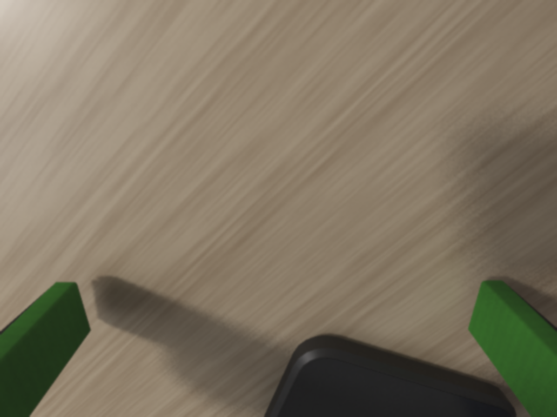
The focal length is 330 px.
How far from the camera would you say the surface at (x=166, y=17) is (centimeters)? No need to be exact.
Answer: 7 cm
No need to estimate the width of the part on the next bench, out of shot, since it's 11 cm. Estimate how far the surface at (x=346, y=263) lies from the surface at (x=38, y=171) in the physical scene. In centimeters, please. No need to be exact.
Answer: 8 cm
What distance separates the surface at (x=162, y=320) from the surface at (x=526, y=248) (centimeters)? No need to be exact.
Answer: 10 cm
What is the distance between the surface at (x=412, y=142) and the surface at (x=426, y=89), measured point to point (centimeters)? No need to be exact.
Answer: 1 cm
